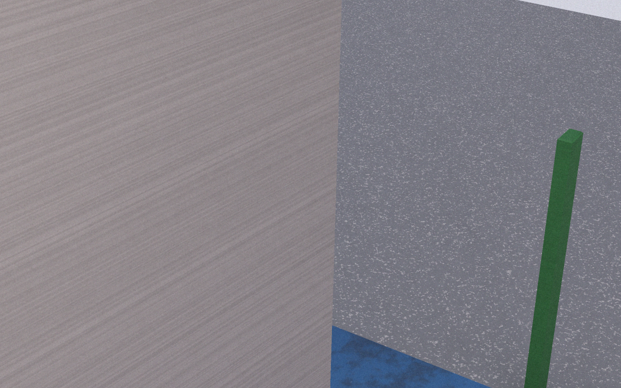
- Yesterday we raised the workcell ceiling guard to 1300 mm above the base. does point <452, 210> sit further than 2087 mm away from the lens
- yes
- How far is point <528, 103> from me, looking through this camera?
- The camera is 4042 mm from point <528, 103>.
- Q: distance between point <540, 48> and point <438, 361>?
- Roughly 2228 mm.
